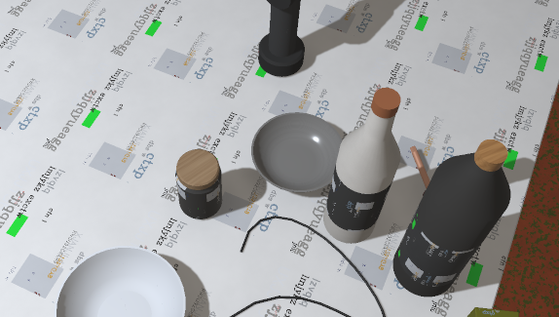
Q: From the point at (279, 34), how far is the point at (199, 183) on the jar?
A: Approximately 30 cm
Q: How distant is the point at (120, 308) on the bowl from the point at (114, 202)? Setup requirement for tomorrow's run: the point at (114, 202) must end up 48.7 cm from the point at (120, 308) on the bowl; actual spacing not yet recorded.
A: Approximately 16.8 cm
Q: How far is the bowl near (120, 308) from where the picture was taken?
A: Approximately 95.2 cm
